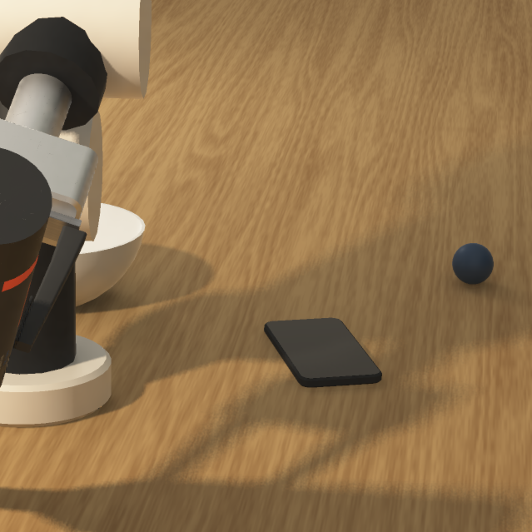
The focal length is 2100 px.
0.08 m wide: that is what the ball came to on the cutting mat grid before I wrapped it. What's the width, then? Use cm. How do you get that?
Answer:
Physical size = 8.0 cm (given)
So the width is 8.0 cm.
